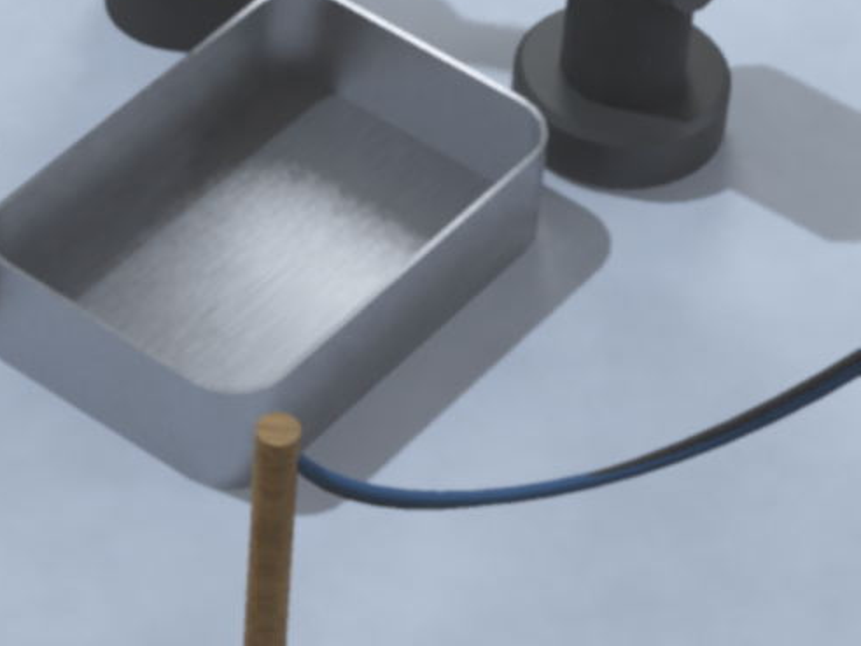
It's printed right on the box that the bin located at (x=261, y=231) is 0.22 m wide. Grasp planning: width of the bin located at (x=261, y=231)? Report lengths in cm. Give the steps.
Physical size ~ 22.0 cm, as given
No estimate is needed, so the answer is 22.0 cm.
